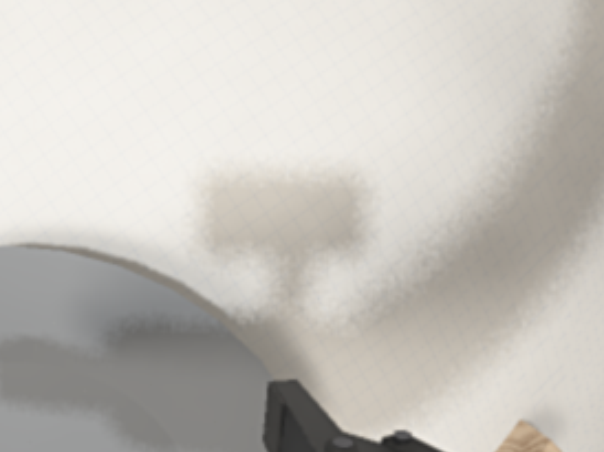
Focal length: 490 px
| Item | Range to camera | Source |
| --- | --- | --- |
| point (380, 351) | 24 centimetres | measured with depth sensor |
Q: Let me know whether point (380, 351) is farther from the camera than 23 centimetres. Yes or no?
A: Yes.
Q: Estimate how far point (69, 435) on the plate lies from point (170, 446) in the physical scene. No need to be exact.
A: Roughly 5 centimetres.
